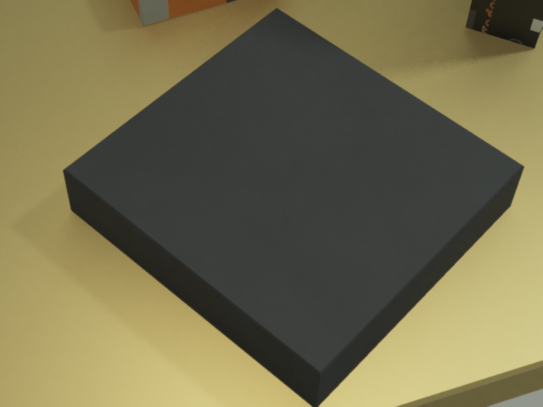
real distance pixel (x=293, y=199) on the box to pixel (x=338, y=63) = 9cm.
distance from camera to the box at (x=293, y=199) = 49cm.
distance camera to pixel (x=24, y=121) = 55cm.
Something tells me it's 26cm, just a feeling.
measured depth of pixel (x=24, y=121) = 55cm.
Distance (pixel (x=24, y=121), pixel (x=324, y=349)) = 21cm.
